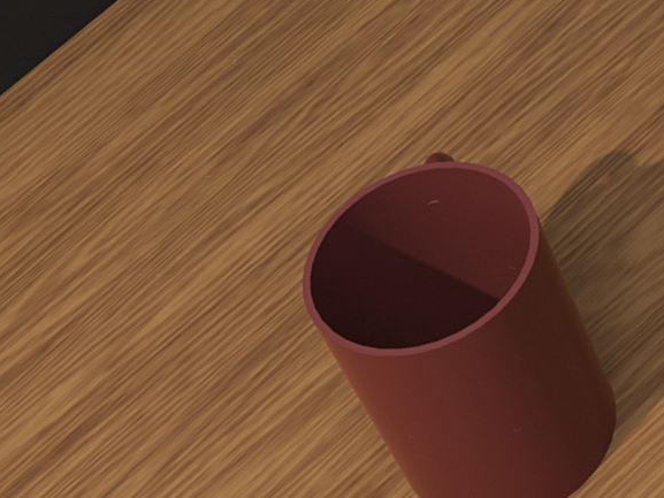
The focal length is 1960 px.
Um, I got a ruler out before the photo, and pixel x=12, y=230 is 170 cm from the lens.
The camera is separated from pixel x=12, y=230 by 170 cm.
